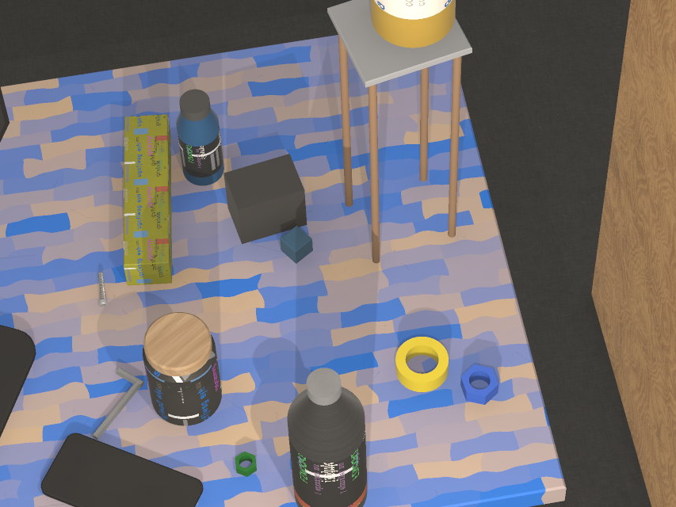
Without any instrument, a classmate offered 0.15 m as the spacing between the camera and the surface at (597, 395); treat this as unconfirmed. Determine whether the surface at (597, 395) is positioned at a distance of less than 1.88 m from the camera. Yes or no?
no
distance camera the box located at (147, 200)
Around 2.19 m.
